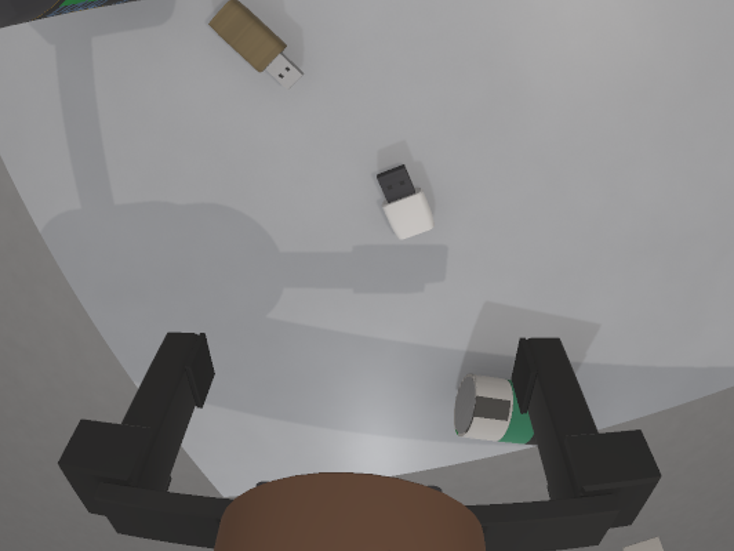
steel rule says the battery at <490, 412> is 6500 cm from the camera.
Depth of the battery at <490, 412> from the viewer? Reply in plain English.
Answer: That 6500 cm doesn't fit this picture. I'd estimate 23.9 cm.
